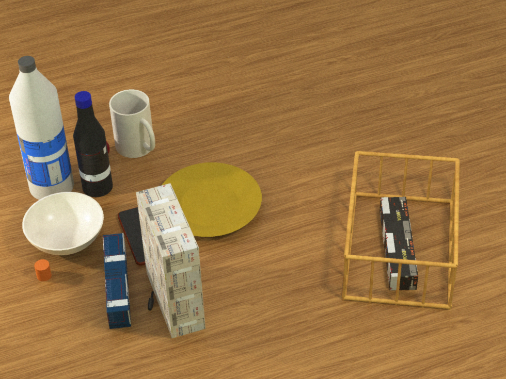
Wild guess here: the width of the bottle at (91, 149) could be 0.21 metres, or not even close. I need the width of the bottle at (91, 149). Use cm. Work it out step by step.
Distance ≈ 218.0 cm
Edges: (75, 146), (105, 141)
Apparent size = √((105 − 75)² + (146 − 141)²) = 30 px
Focal length ≈ 1160 px
Physical size = distance × apparent size ÷ focal length = 218.0 × 30 ÷ 1160 = 5.6 cm
